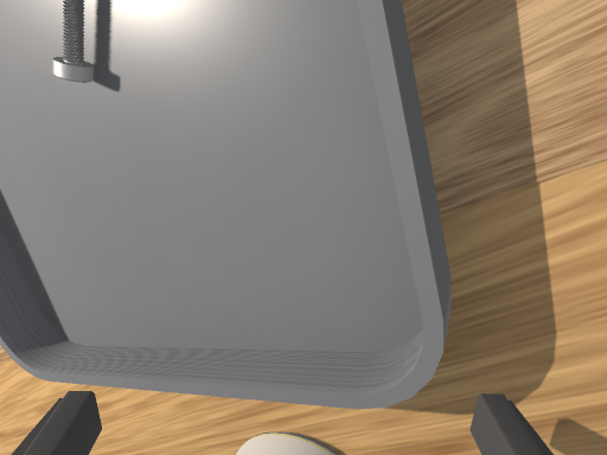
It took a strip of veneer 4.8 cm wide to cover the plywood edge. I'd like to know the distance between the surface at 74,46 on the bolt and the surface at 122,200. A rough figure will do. ~7 cm
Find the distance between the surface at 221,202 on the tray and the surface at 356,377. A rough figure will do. ~9 cm
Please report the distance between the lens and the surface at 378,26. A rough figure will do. ~10 cm
